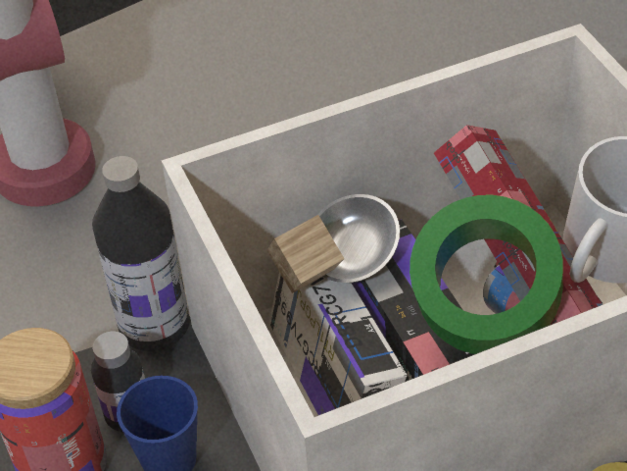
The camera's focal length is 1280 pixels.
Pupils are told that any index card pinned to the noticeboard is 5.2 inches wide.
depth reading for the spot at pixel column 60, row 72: 58.4 inches.
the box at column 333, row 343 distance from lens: 42.1 inches.
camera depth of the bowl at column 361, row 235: 44.3 inches.
